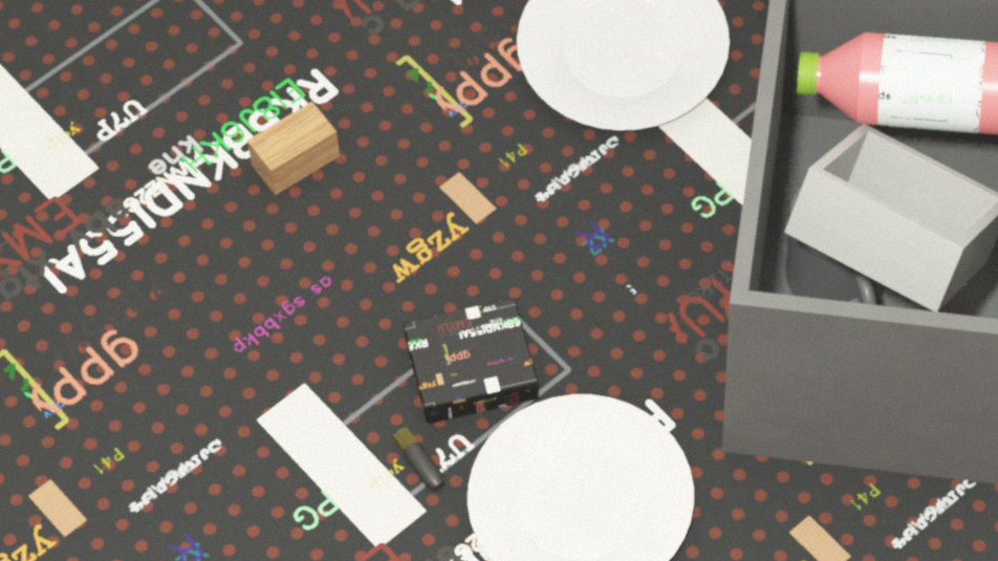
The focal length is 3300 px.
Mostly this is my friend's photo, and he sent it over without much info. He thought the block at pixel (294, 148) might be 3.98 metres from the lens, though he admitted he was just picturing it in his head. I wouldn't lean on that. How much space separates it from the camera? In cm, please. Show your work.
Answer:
Physical span ~ 4.6 cm
Edge pixels: (278, 121), (309, 174)
Span in pixels = sqrt((309 - 278)**2 + (174 - 121)**2) = 61 px
Distance from the camera = focal length * physical span / span in pixels = 3300 * 4.6 / 61 = 248.9 cm
